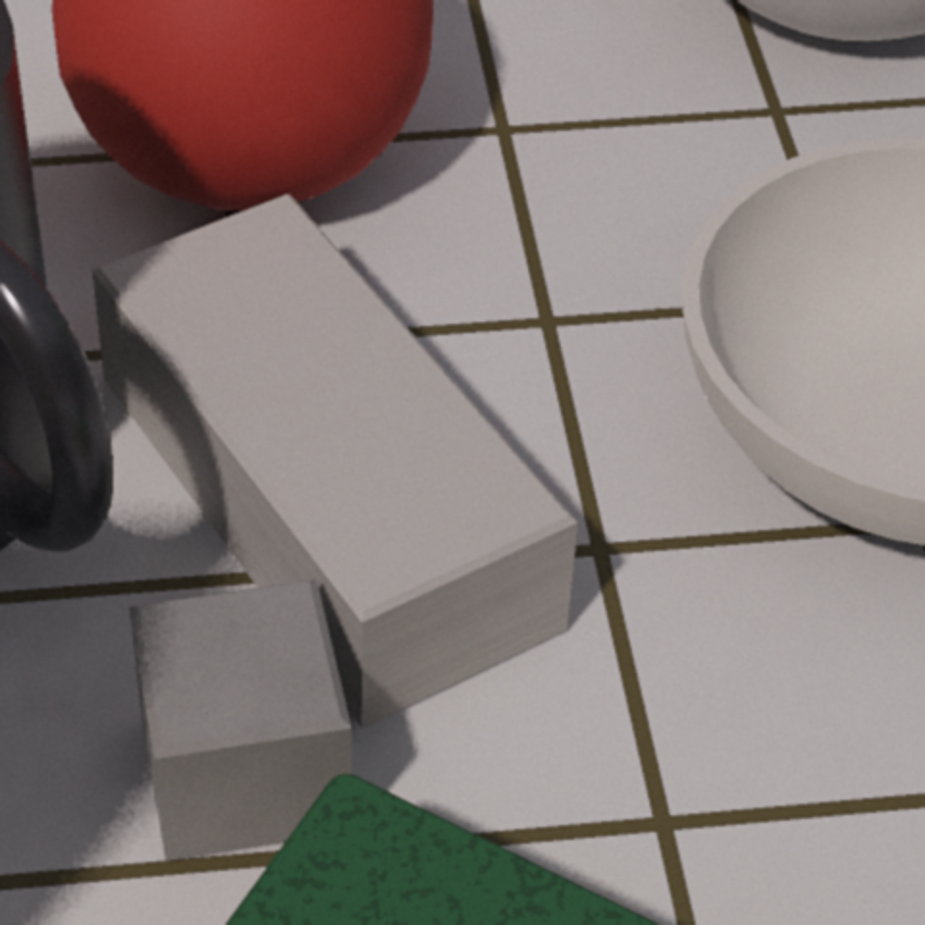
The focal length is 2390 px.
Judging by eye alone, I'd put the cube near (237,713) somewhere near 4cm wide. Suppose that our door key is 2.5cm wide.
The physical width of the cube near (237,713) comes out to 3cm.
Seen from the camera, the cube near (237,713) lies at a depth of 37cm.
